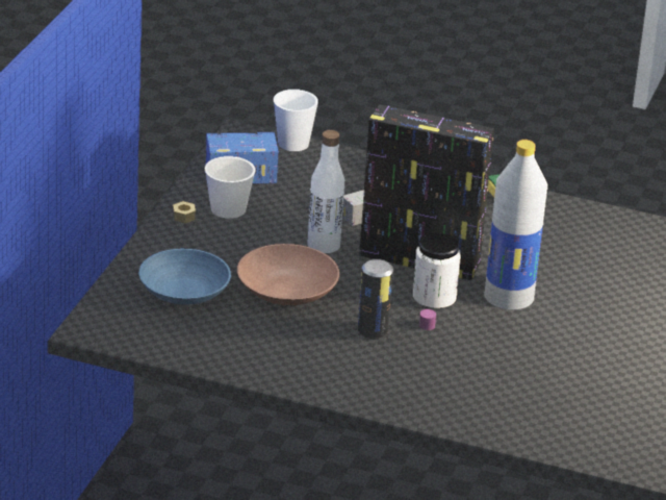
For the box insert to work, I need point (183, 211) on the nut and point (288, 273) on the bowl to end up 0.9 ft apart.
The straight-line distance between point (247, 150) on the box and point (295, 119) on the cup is 0.5 ft.
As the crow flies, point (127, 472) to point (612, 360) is 4.5 ft.
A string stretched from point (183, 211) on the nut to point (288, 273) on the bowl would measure 0.8 ft.
